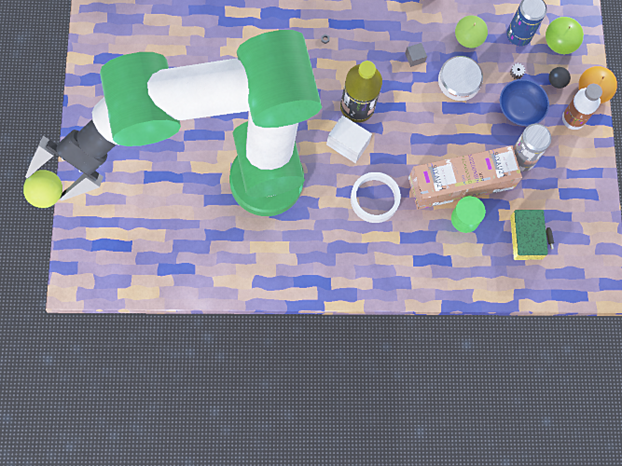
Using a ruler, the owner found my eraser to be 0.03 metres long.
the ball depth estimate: 2.43 metres
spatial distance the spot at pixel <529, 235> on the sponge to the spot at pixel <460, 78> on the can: 0.33 metres
